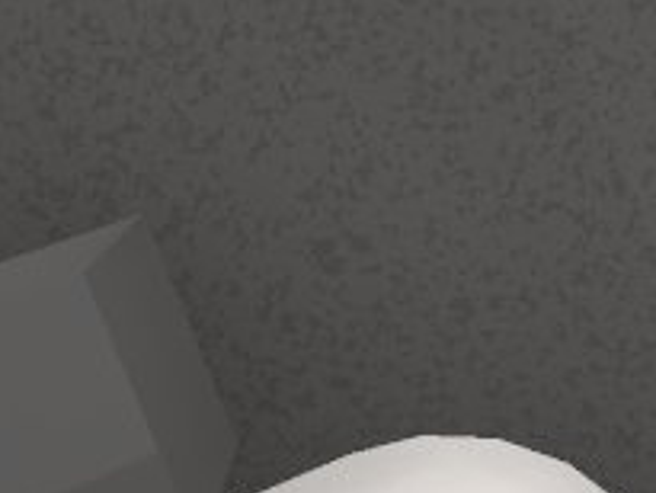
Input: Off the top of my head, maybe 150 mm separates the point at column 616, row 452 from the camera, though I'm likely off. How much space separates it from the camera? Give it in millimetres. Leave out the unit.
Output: 207
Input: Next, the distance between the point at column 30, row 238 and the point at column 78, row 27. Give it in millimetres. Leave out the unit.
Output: 33
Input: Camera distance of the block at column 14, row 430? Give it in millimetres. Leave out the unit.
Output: 175
